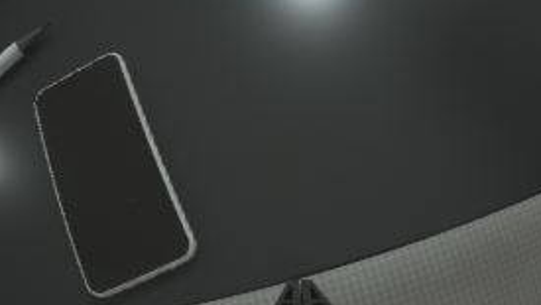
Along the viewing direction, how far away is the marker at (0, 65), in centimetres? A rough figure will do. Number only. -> 26
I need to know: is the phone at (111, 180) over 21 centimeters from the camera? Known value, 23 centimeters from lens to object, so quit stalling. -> yes
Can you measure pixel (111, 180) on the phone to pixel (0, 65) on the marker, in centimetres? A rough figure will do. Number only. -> 13
